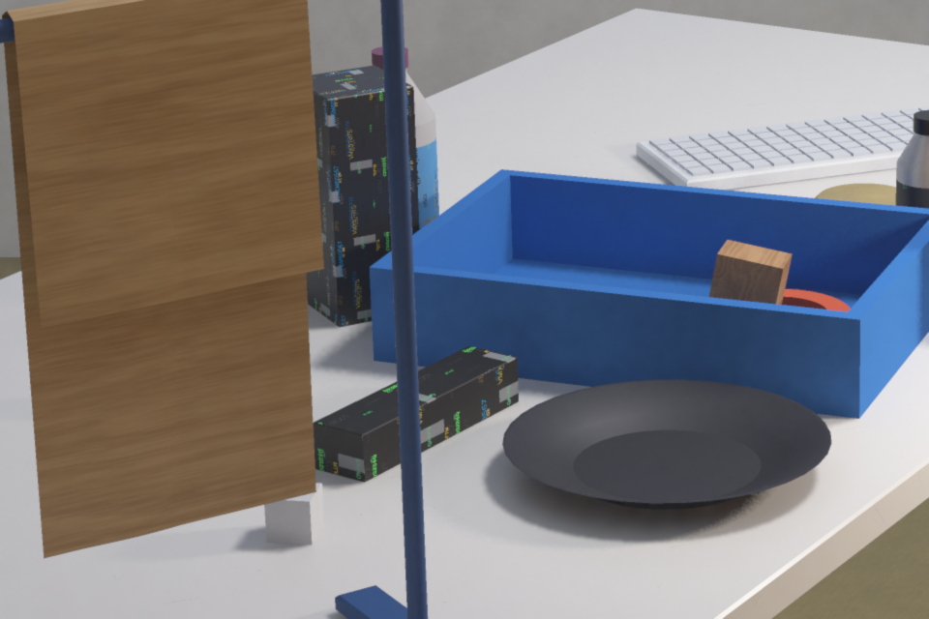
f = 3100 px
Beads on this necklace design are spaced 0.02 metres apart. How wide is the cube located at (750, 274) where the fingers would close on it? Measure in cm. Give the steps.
Distance from the camera ≈ 229.4 cm
Endpoints: (715, 267), (785, 281)
Apparent size = √((785 − 715)² + (281 − 267)²) = 71 px
Physical size = distance from the camera × apparent size / focal length = 229.4 × 71 / 3100 = 5.3 cm
